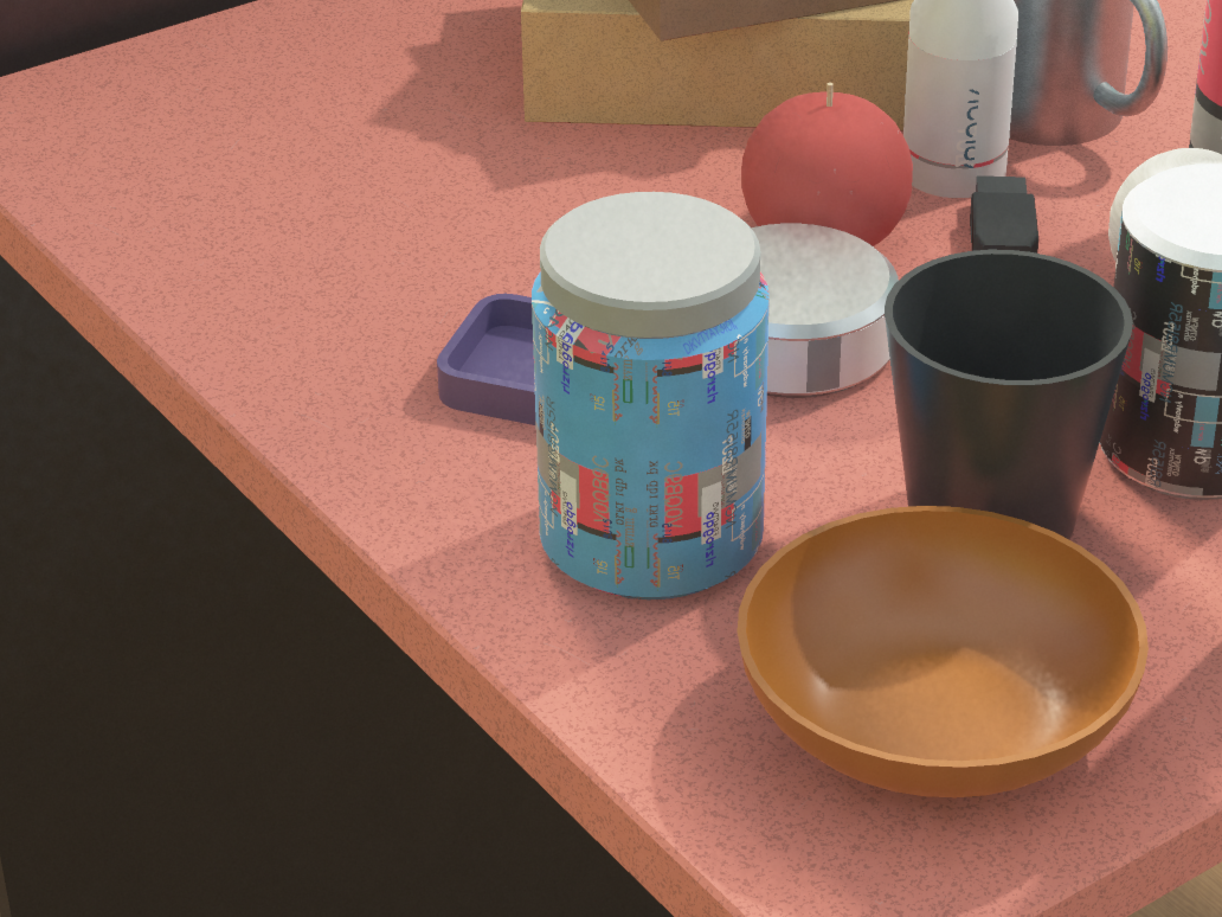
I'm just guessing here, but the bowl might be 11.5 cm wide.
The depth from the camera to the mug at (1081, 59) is 130.2 cm.
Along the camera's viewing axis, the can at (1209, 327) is 105.6 cm out.
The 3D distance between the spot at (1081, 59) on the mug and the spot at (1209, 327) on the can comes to 27.9 cm.
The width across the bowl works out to 13.7 cm.
